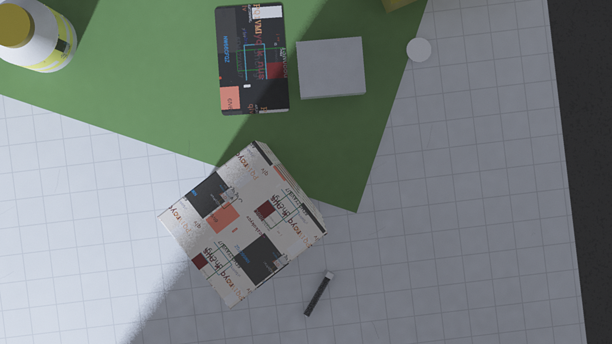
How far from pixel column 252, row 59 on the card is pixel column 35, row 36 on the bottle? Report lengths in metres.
around 0.172 meters
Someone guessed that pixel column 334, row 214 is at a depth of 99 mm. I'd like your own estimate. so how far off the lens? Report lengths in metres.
around 0.82 meters
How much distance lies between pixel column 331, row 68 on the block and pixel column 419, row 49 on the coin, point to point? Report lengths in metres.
around 0.078 meters
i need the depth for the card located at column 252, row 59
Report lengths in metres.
around 0.816 meters
